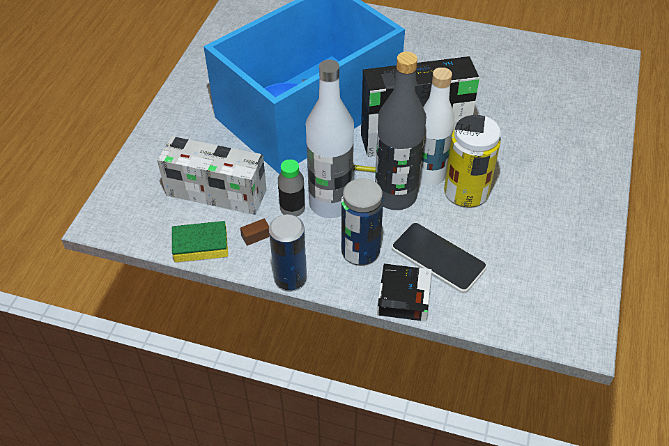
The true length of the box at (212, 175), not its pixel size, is 7.3 in.
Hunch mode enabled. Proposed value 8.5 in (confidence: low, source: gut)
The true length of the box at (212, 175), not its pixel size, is 7.3 in.
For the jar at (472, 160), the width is 3 in.
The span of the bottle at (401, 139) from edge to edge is 2.8 in.
